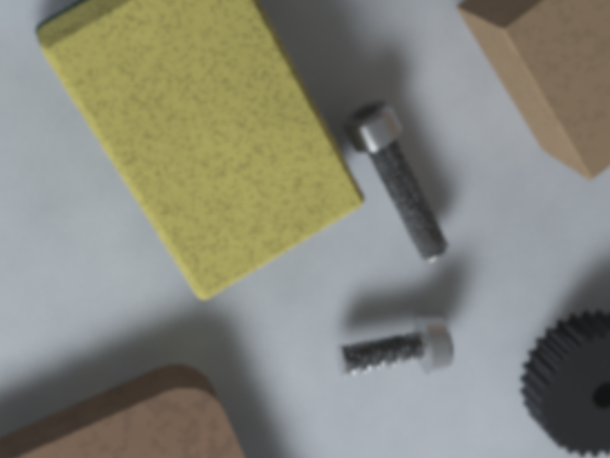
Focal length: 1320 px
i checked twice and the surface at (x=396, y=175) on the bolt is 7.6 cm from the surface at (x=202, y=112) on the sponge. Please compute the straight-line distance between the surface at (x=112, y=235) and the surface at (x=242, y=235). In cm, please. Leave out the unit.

4.8

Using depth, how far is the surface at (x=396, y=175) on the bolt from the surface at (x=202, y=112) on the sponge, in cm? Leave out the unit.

7.6

